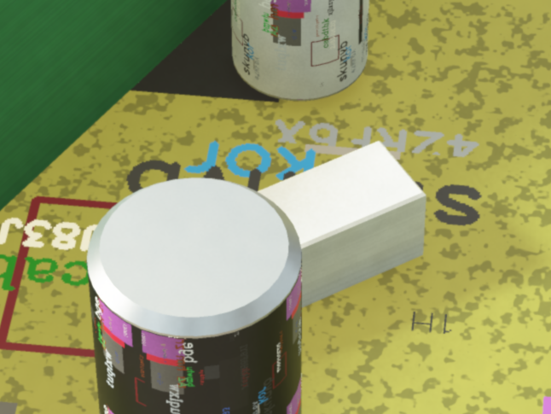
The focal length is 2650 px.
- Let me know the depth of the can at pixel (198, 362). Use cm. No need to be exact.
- about 80 cm
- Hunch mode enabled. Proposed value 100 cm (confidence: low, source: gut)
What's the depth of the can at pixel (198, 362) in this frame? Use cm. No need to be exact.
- about 80 cm
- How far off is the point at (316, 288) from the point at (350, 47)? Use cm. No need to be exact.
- about 11 cm
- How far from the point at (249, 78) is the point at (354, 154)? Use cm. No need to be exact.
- about 8 cm
